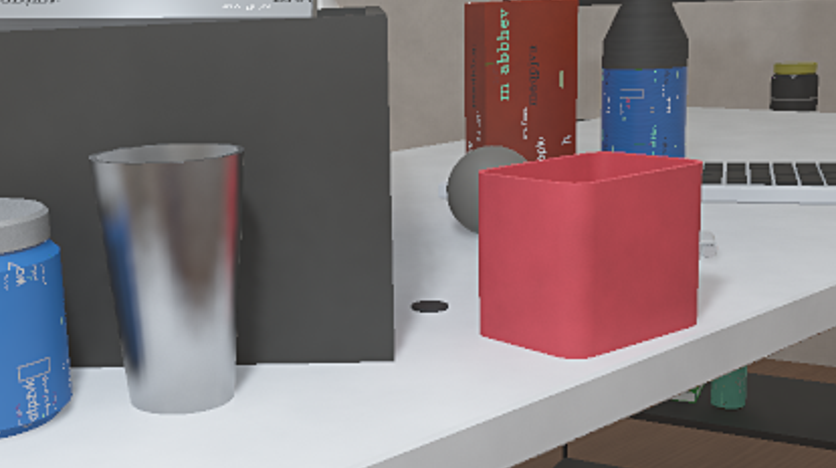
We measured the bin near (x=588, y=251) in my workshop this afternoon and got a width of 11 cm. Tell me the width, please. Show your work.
Real size ≈ 11.0 cm (given)
Answer: 11.0 cm
